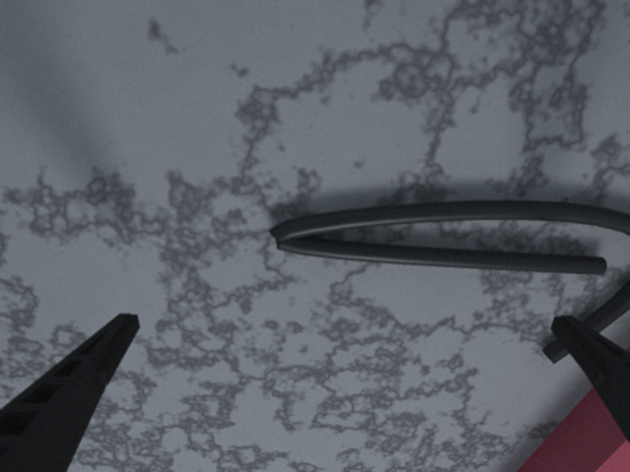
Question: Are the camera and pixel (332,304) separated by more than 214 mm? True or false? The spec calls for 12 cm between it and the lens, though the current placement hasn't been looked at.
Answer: False

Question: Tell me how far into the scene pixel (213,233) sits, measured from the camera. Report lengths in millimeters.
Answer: Roughly 125 mm

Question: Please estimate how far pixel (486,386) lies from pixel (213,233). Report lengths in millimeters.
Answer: Roughly 108 mm

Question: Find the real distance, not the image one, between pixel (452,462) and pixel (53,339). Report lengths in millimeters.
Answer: Roughly 151 mm

